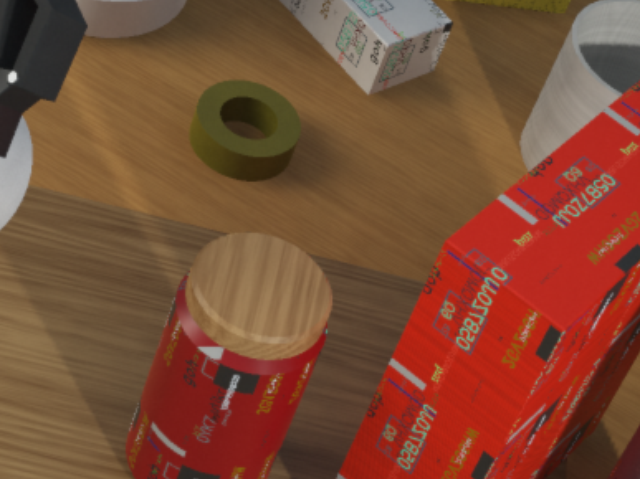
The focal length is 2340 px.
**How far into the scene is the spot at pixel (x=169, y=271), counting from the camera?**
118.5 cm.

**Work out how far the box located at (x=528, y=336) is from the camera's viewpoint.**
95.6 cm.

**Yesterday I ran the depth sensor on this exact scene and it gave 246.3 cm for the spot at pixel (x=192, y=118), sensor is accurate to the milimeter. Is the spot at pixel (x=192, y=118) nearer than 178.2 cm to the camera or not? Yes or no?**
No.

